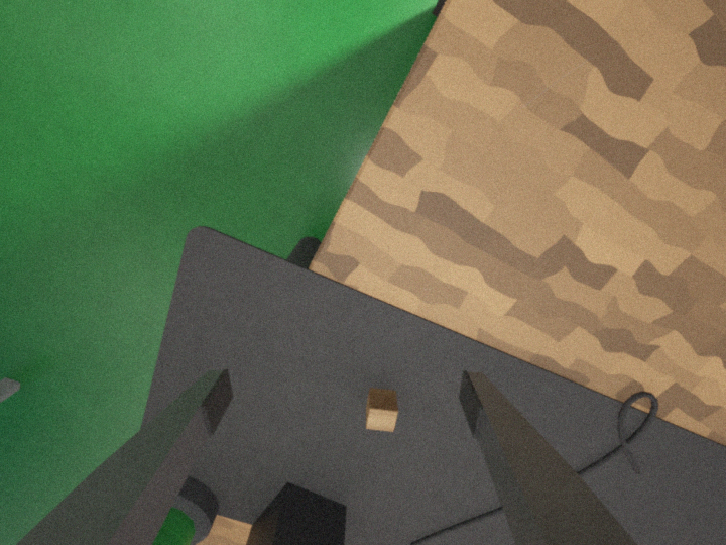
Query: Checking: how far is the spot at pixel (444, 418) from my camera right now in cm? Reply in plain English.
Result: The distance between the lens and the spot at pixel (444, 418) is 25.1 cm.
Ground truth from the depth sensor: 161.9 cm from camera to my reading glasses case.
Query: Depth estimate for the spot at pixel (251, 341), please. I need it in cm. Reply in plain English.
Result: The distance between the lens and the spot at pixel (251, 341) is 22.5 cm.
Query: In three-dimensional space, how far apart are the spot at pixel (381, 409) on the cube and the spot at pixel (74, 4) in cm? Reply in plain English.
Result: The distance from the spot at pixel (381, 409) on the cube to the spot at pixel (74, 4) is 119.2 cm.
